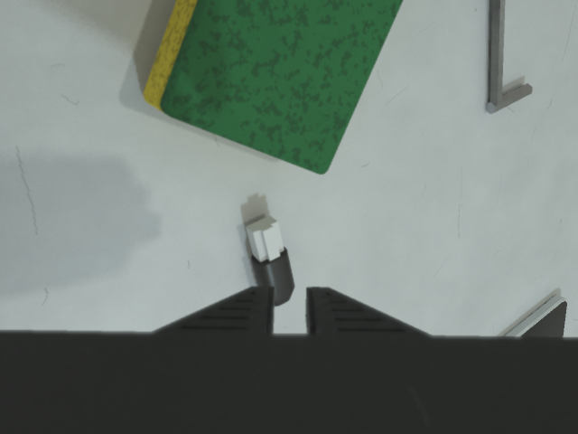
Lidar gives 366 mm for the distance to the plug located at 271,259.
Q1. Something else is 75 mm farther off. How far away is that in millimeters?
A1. 441 mm

